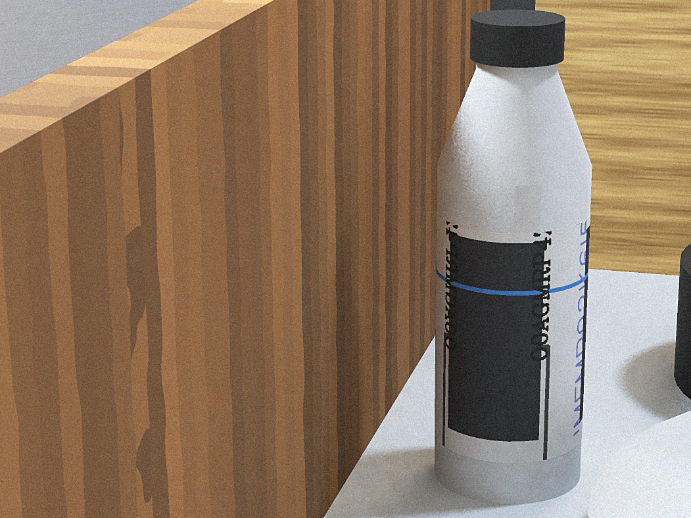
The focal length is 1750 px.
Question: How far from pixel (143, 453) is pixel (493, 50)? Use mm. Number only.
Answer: 201

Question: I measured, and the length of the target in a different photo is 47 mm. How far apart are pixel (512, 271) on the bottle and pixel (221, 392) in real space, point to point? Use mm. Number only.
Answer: 133

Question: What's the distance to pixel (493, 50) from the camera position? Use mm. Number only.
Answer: 545

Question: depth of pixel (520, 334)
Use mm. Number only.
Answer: 561

